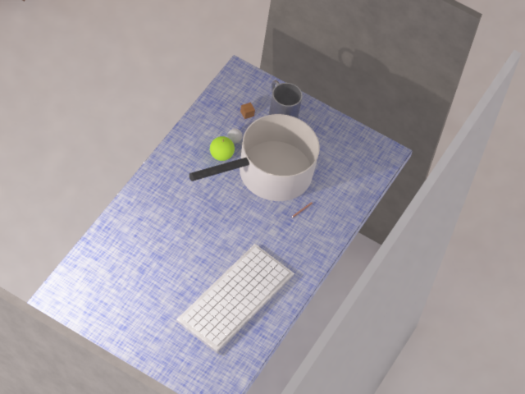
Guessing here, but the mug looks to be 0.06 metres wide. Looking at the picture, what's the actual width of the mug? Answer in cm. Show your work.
Distance ≈ 402.5 cm
Opposite edges: (271, 97), (300, 100)
Size in pixels = √((300 - 271)² + (100 - 97)²) = 29 px
Focal length ≈ 1490 px
Actual size = distance · size in pixels / focal length = 402.5 · 29 / 1490 = 7.8 cm
